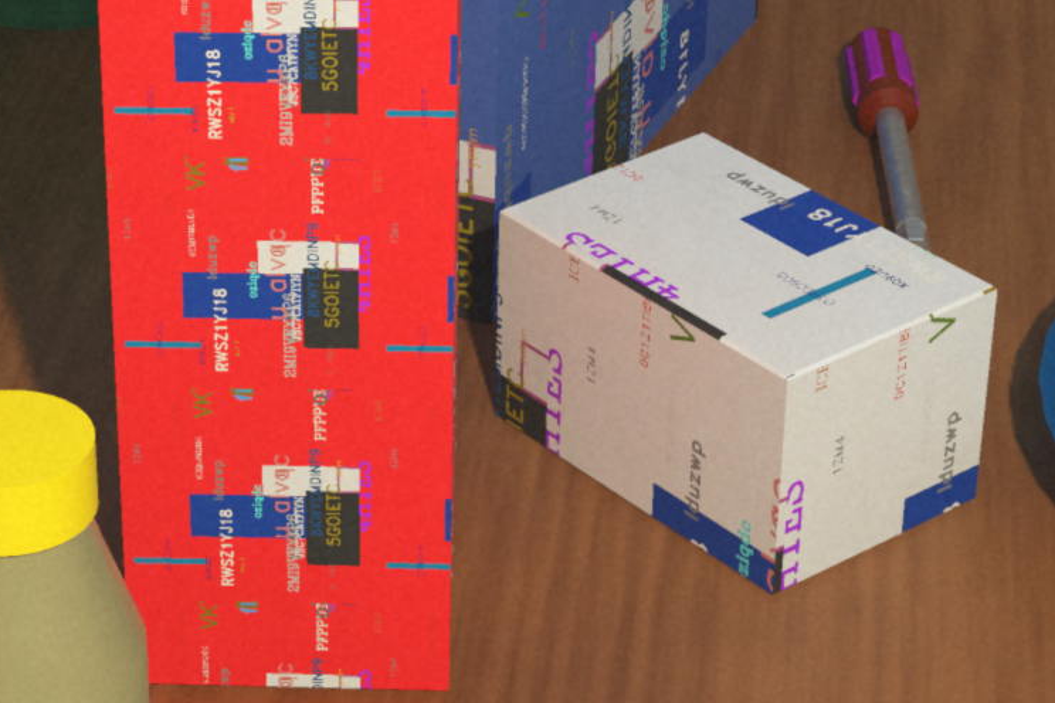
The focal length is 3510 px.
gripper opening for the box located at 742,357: 82 millimeters
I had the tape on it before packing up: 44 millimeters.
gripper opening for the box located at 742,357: 44 millimeters
